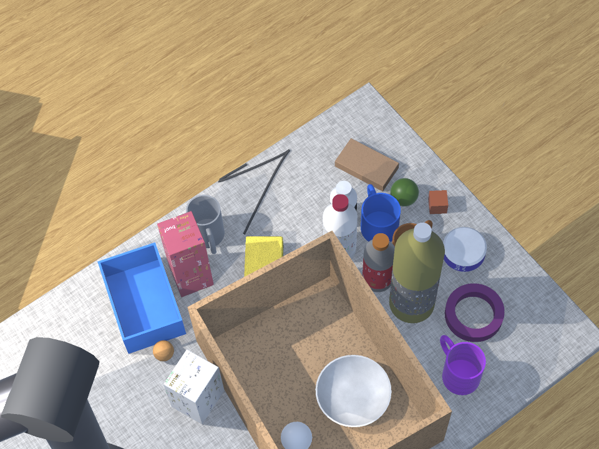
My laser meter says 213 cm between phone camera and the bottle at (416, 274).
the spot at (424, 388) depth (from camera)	212 cm
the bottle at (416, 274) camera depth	213 cm
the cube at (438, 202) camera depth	241 cm
